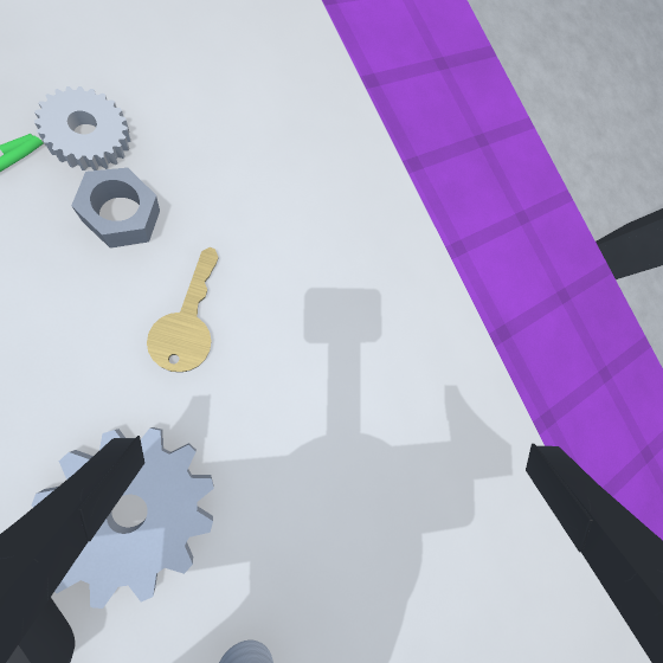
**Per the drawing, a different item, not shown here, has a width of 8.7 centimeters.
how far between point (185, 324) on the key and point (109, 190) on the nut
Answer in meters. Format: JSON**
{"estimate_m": 0.061}

